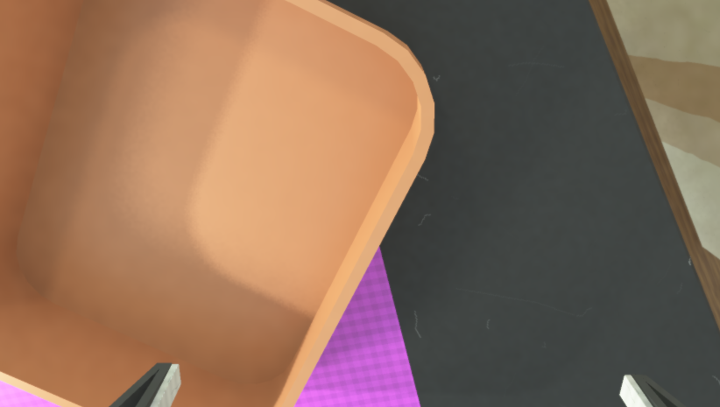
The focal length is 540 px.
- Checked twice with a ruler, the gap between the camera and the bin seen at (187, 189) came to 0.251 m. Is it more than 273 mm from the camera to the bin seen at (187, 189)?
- No.
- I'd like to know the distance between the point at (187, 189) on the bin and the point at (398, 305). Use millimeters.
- 113 mm.
